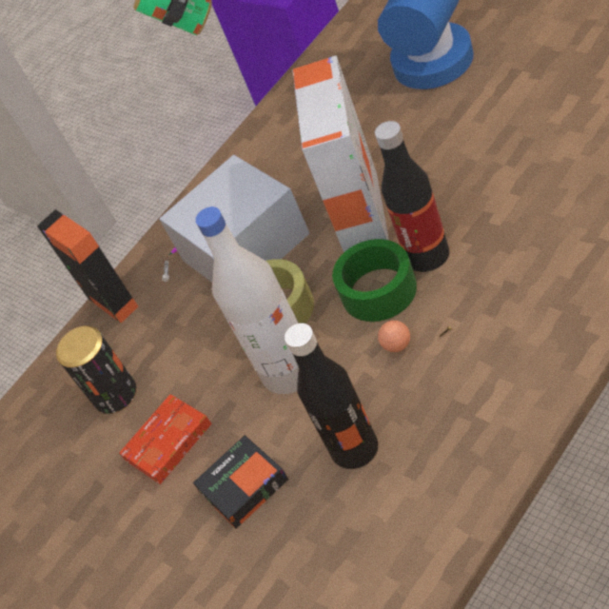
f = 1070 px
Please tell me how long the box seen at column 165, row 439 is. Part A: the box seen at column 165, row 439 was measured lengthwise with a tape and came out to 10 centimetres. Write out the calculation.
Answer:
Real size: about 10.0 cm (from the question)
So the length is 10.0 cm.
